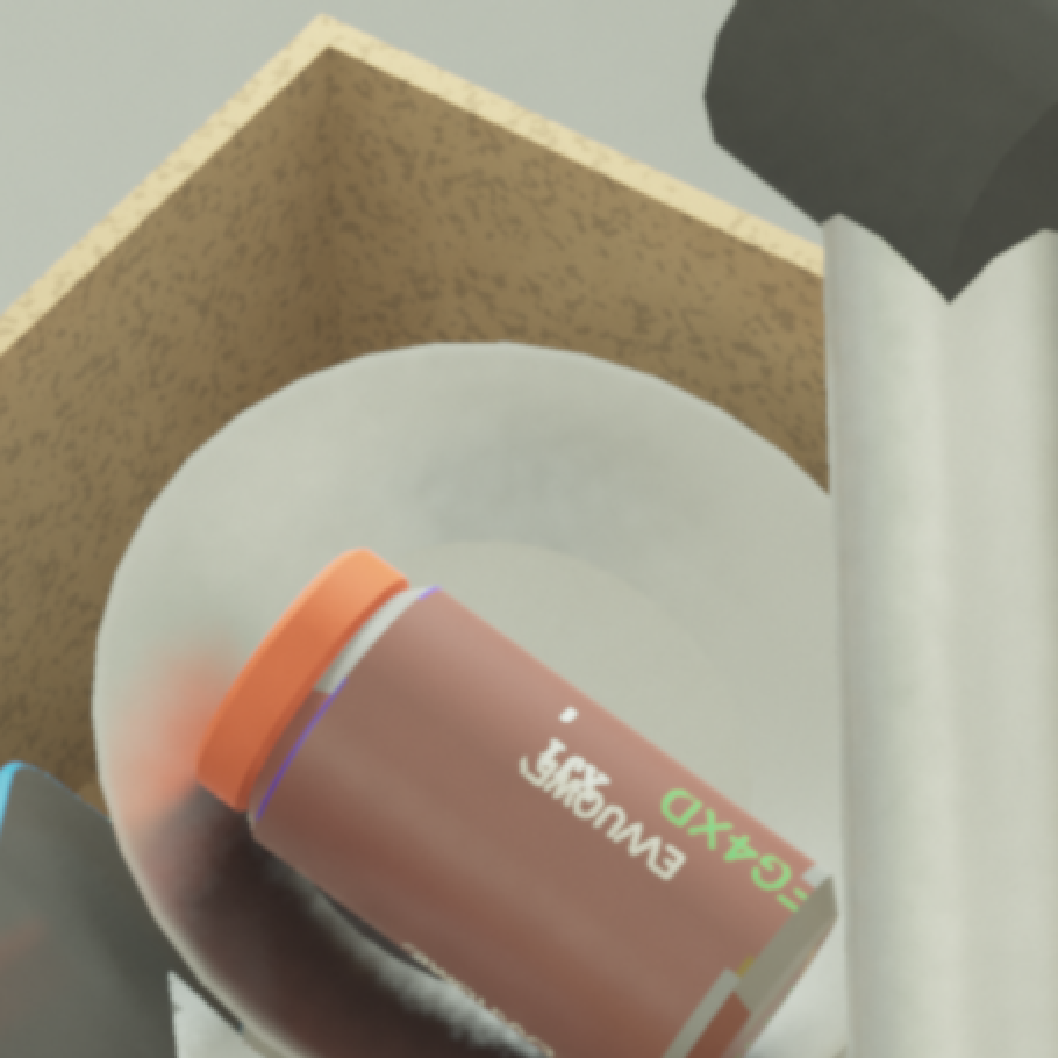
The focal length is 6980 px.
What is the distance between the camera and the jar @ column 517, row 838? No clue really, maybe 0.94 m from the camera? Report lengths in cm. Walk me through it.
True span ≈ 13.8 cm
Edges: (261, 647), (769, 1024)
Apparent span = √((769 - 261)² + (1024 - 647)²) = 633 px
Distance = focal length · true span / apparent span = 6980 · 13.8 / 633 = 152.2 cm
